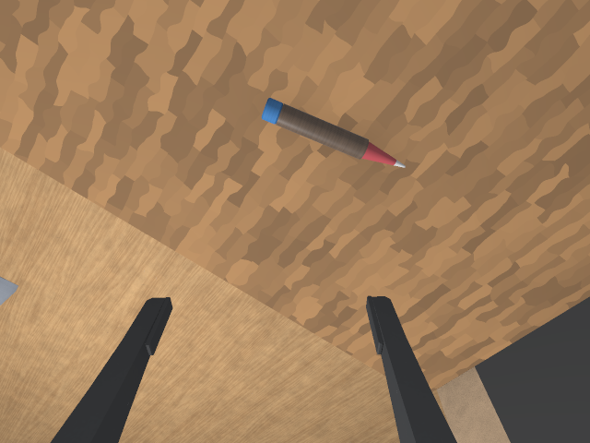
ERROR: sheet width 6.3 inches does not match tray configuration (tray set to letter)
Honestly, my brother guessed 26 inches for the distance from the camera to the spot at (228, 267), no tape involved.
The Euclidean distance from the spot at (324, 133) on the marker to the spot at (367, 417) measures 66.1 inches.
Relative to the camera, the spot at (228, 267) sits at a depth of 13.4 inches.
